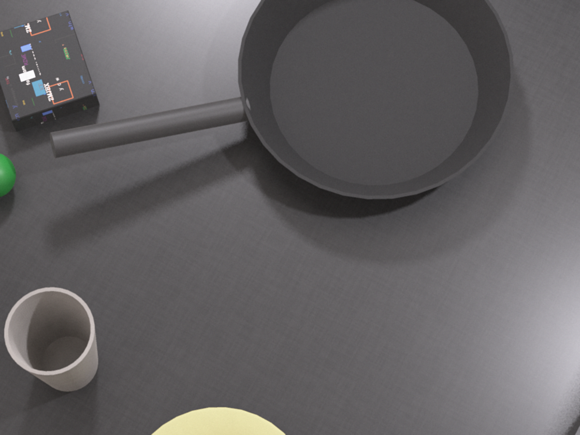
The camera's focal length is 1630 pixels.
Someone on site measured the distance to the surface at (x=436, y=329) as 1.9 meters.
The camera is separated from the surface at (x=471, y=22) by 2 meters.
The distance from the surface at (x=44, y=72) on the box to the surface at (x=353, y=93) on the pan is 0.4 meters.
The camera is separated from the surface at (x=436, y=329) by 1.9 meters.
